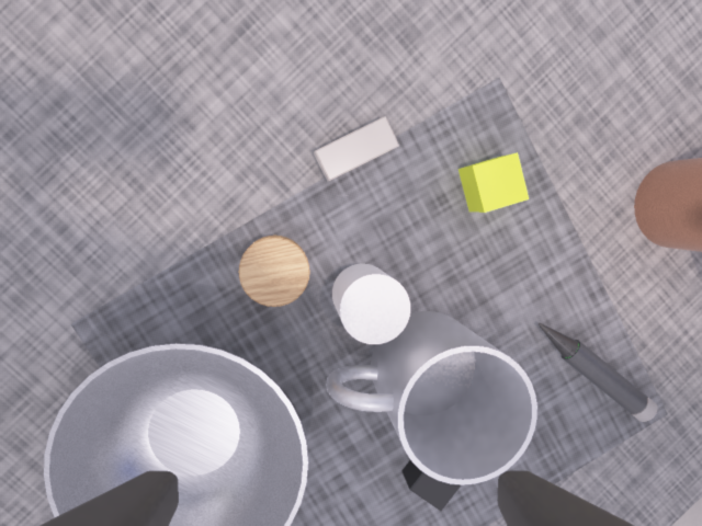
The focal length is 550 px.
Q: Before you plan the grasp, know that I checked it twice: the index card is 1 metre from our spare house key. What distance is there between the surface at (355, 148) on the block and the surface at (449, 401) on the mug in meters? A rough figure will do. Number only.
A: 0.2
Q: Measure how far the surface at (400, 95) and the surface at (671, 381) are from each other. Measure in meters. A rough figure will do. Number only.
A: 0.31
